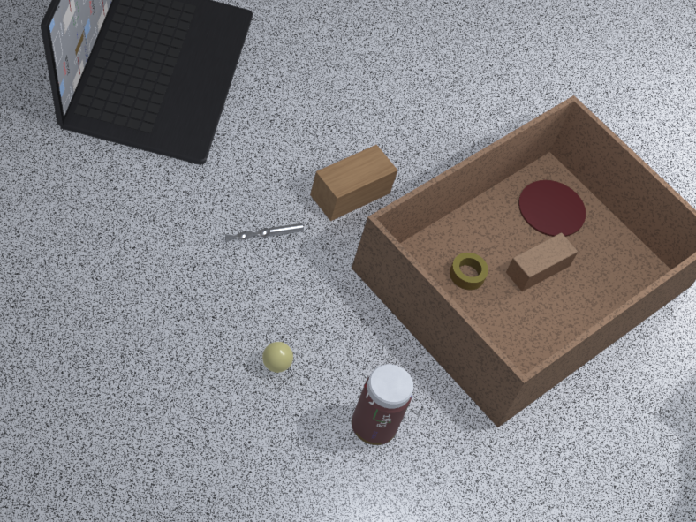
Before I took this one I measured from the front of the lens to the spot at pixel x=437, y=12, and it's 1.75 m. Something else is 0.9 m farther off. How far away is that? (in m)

2.65 m.

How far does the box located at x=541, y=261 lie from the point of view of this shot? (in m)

1.51 m.

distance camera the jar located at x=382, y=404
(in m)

1.31 m.

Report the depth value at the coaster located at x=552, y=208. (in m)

1.59 m.

